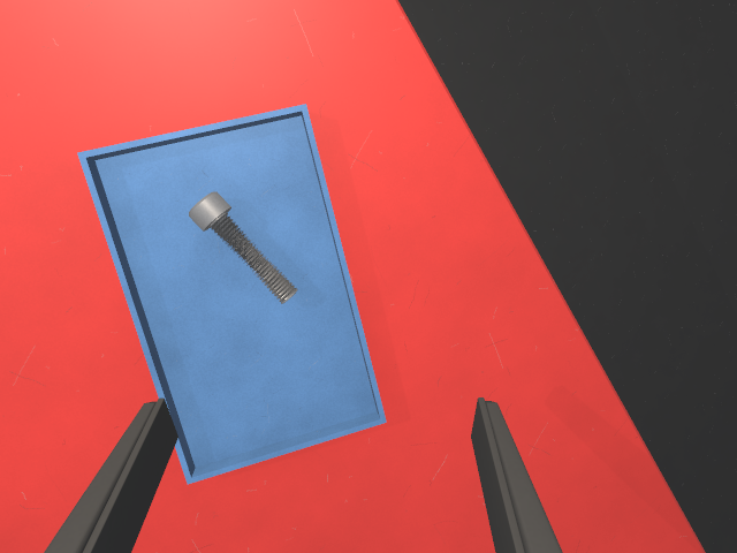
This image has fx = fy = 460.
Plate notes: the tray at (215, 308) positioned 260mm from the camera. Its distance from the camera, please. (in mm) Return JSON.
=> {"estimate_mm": 260}
